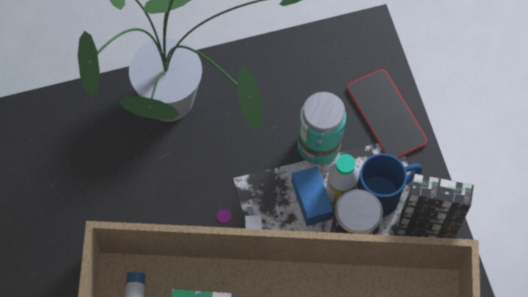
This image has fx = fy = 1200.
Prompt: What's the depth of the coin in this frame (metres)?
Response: 1.97 m

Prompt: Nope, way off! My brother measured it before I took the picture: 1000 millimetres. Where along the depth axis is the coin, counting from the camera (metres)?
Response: 1 m

